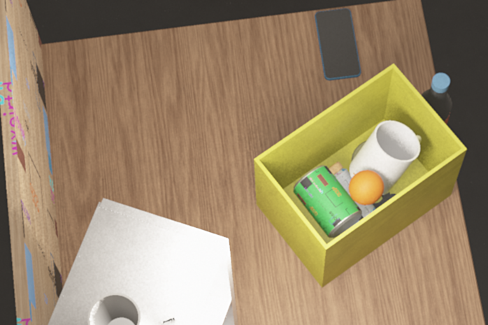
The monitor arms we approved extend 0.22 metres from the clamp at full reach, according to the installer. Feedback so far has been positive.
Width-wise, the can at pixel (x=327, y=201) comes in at 0.07 metres.
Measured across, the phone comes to 0.07 metres.
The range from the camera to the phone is 2.54 metres.
